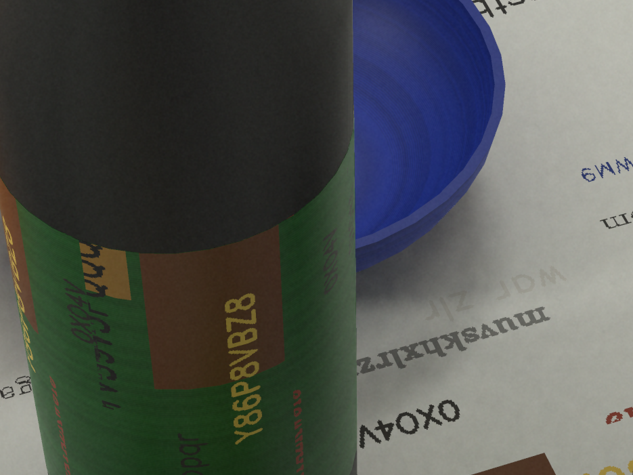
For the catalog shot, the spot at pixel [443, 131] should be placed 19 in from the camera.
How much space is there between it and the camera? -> 26 in.
